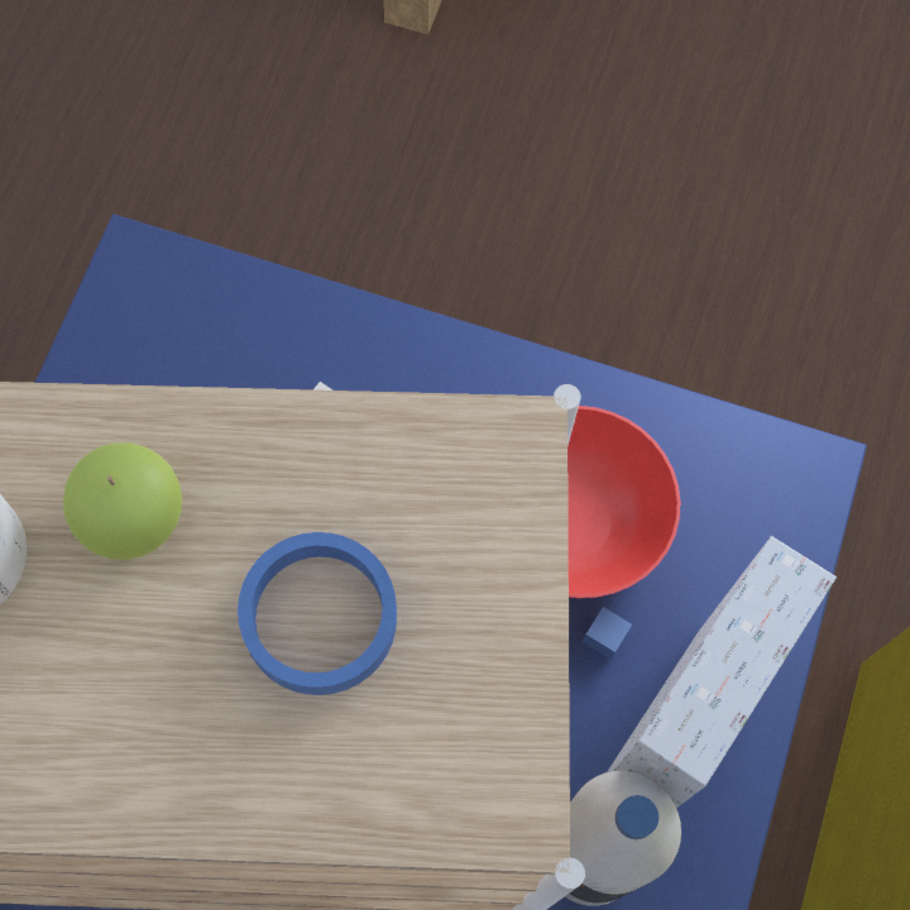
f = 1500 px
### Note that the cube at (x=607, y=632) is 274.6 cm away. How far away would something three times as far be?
That would be 823.8 cm.

